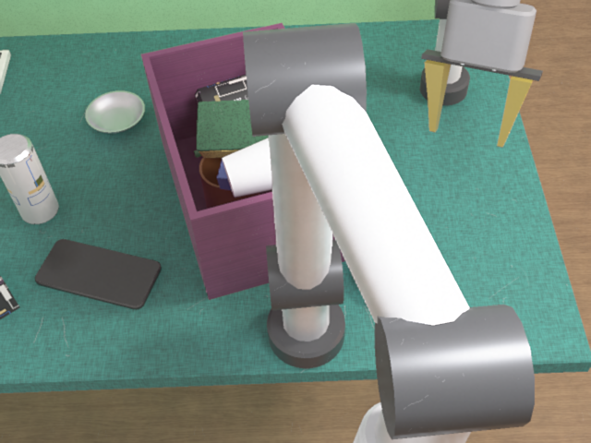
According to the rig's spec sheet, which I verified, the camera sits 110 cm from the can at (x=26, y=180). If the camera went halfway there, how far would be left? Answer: 55 cm.
